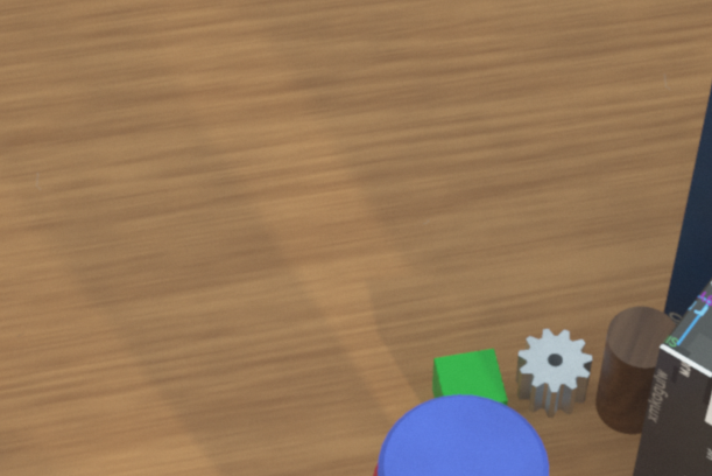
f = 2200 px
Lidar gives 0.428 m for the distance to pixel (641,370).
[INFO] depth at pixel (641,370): 0.428 m
